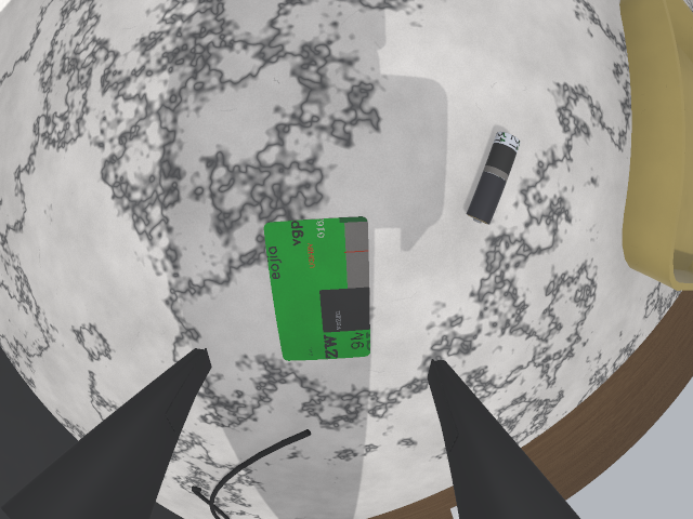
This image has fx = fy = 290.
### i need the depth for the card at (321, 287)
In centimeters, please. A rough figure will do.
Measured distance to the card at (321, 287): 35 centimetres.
35 centimetres.

